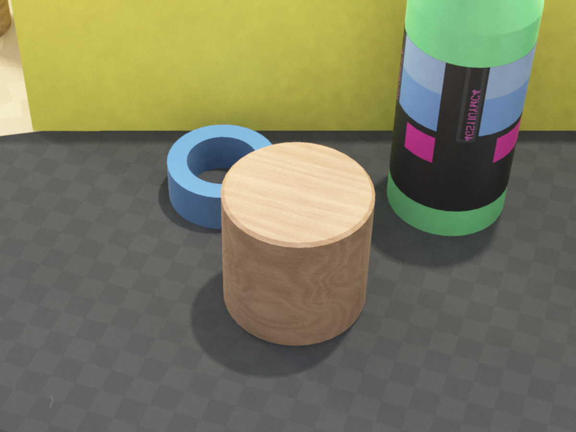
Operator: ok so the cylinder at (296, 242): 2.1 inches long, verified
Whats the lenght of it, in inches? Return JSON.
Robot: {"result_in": 2.1}
